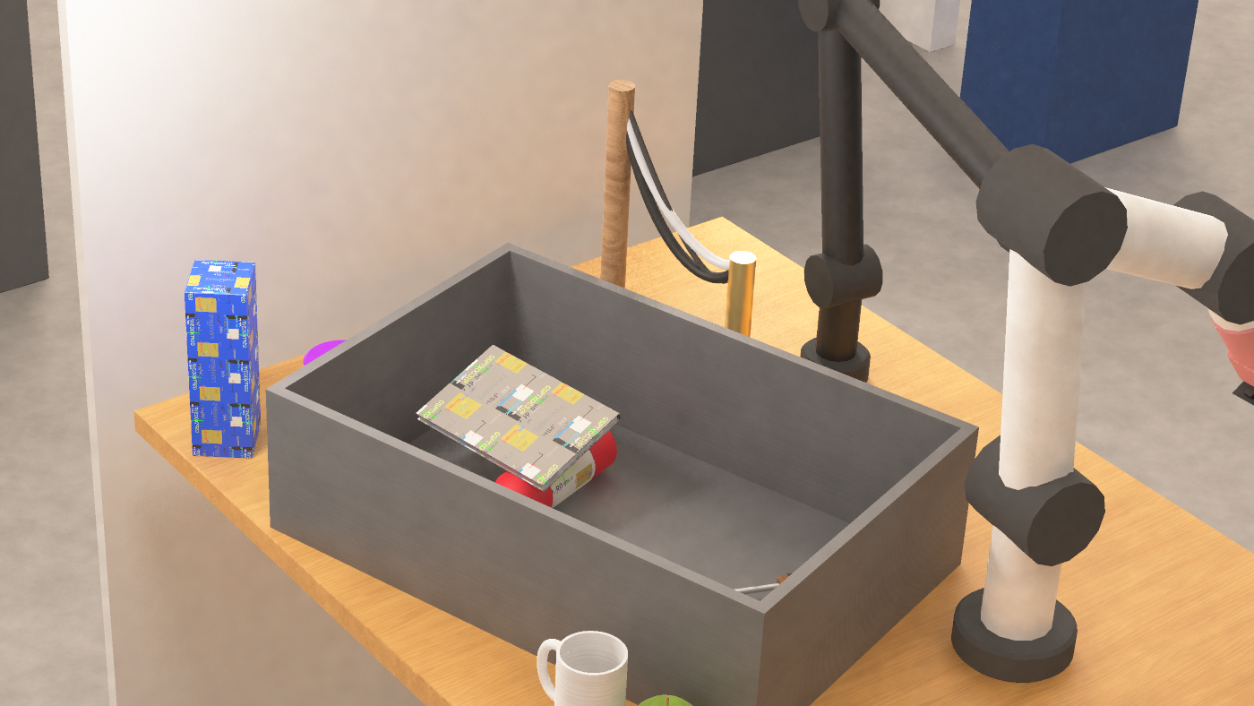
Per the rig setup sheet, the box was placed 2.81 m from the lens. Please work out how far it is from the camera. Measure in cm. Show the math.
Distance ≈ 281.0 cm, as given
There's nothing to calculate: the depth is 281.0 cm.
